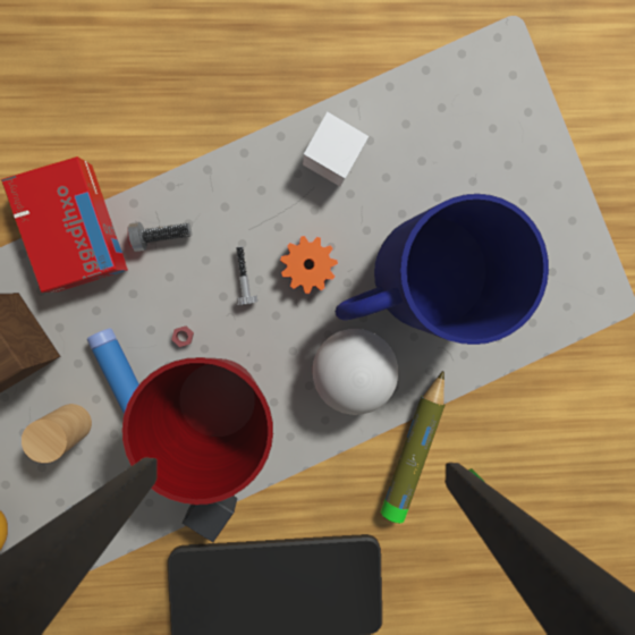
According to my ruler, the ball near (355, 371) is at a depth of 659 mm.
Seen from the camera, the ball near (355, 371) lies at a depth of 659 mm.
